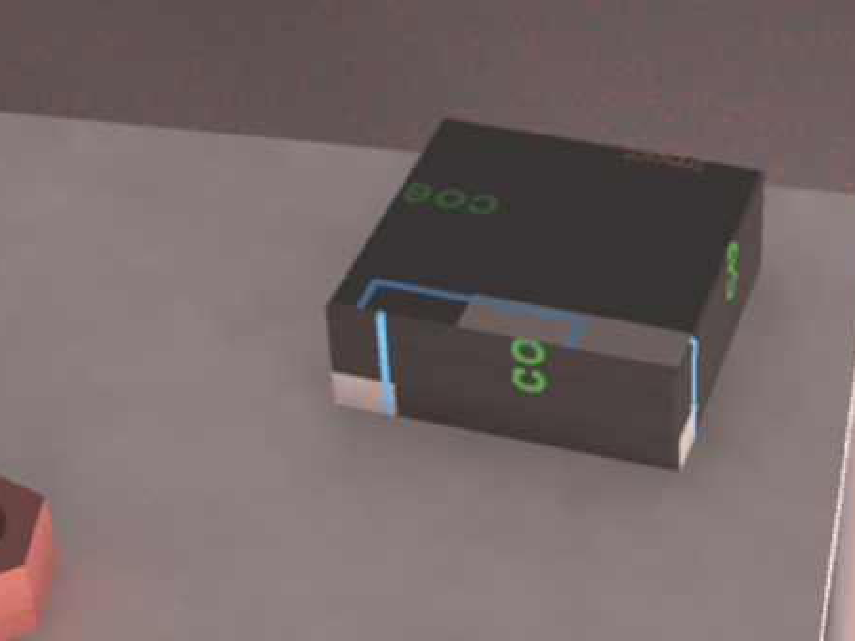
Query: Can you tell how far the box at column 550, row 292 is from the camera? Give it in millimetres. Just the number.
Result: 478
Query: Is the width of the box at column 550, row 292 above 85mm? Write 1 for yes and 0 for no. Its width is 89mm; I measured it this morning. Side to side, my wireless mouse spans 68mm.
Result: 1
